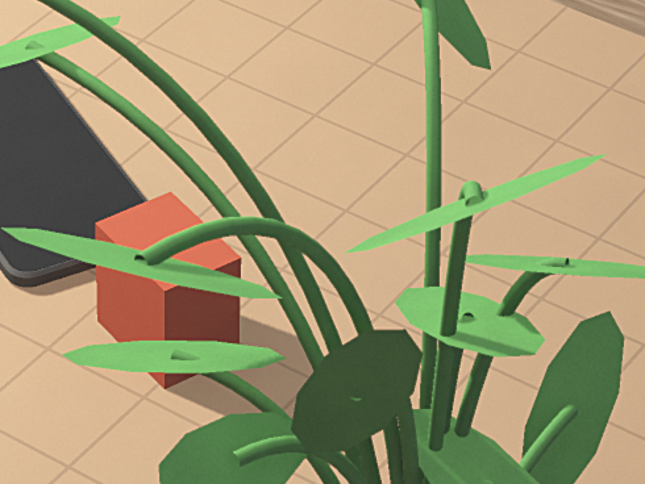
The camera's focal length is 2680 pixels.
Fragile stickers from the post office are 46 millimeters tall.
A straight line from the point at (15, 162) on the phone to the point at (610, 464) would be 292 millimeters long.
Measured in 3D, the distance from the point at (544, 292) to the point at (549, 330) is 23 millimeters.
